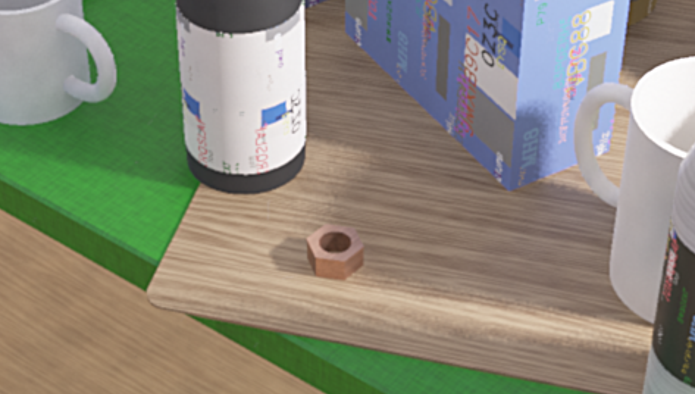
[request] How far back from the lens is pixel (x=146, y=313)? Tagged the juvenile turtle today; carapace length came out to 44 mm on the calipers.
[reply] Around 2044 mm
